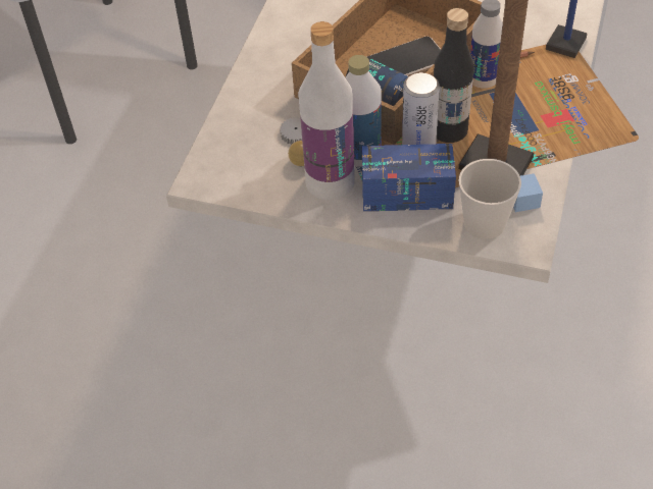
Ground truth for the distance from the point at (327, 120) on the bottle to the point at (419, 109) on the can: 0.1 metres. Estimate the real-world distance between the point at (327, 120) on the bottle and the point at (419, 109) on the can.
0.1 metres.

